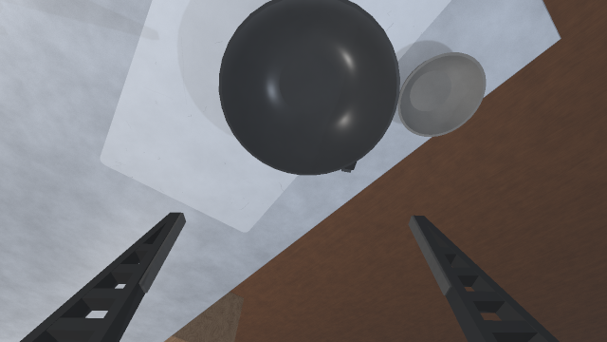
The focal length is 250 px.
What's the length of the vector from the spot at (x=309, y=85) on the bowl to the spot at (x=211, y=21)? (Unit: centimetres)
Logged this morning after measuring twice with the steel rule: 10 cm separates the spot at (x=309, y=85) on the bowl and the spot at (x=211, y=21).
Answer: 10
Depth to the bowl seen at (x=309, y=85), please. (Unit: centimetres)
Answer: 23.8
